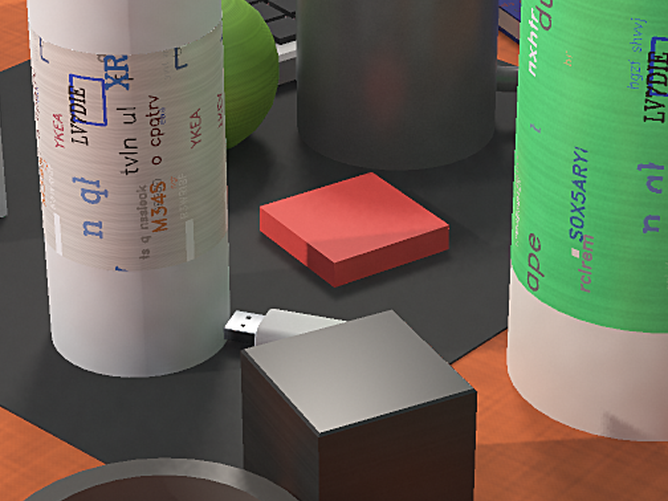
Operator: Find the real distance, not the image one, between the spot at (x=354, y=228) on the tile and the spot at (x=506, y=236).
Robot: From the spot at (x=354, y=228) on the tile to the spot at (x=506, y=236) it is 0.057 m.
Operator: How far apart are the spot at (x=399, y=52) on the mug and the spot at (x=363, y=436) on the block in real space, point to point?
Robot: The segment joining the spot at (x=399, y=52) on the mug and the spot at (x=363, y=436) on the block has a length of 0.248 m.
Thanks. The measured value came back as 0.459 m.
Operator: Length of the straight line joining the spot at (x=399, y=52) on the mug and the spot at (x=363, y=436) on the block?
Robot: Measured point to point, the spot at (x=399, y=52) on the mug and the spot at (x=363, y=436) on the block are 0.459 m apart.
